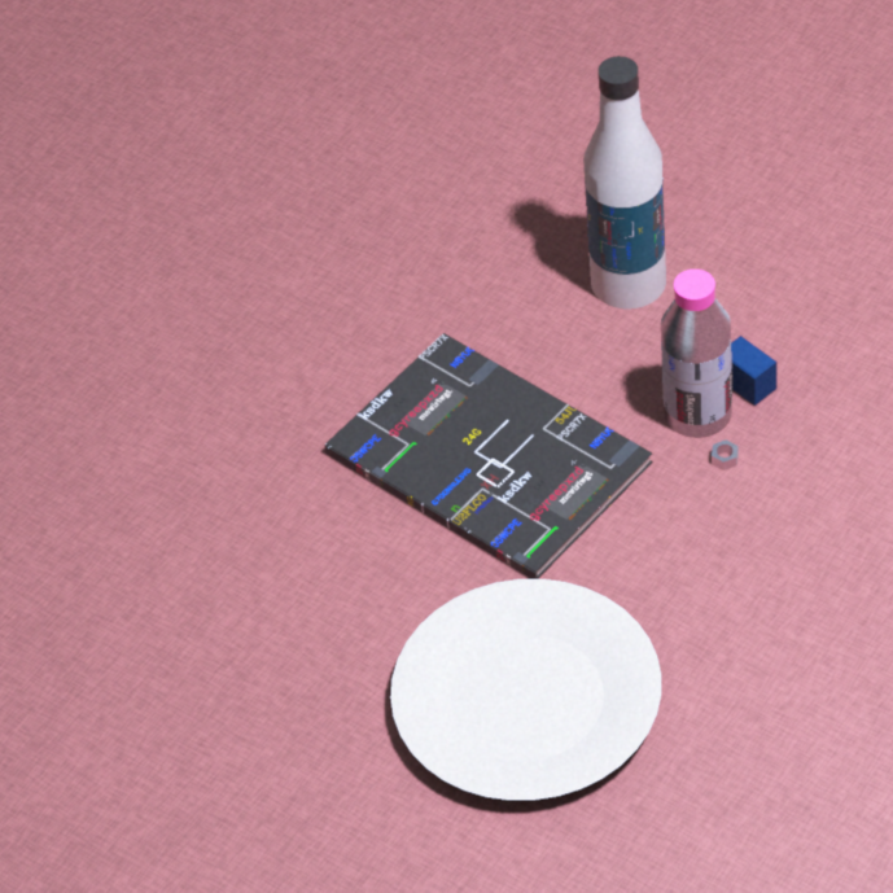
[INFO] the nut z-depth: 2.48 m
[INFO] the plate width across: 0.19 m
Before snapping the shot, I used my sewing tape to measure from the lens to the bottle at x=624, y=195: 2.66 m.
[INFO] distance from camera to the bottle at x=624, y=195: 2.66 m
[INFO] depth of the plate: 2.5 m
